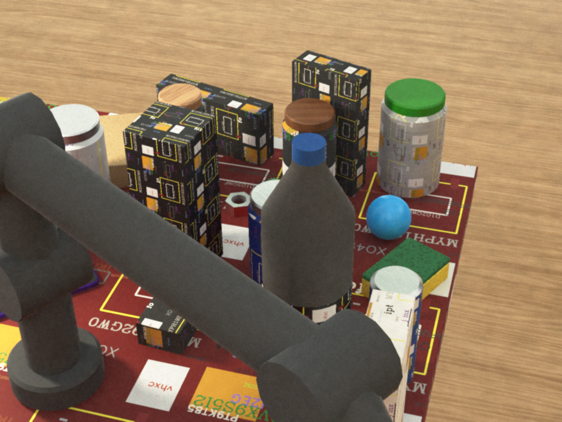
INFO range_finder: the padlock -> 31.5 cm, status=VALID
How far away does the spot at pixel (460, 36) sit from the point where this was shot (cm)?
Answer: 363
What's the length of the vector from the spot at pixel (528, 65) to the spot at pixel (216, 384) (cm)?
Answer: 267
